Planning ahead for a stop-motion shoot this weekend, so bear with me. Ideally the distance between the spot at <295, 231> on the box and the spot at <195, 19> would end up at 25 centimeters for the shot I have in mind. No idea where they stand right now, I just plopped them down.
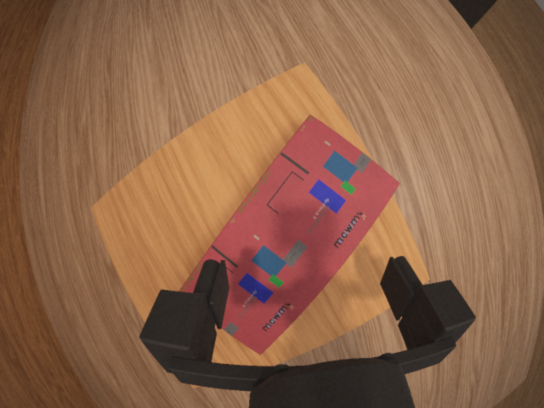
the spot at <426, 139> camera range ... 21.8 centimeters
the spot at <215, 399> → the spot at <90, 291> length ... 24.1 centimeters
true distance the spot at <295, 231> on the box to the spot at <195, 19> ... 32.4 centimeters
